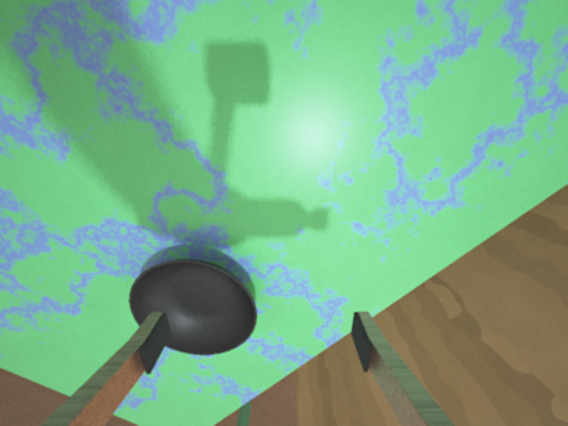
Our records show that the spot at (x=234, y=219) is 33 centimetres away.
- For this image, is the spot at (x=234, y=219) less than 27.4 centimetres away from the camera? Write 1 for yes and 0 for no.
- 0
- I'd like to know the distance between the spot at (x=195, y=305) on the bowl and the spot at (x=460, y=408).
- 69.7 centimetres
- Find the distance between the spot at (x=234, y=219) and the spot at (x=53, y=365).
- 53.5 centimetres
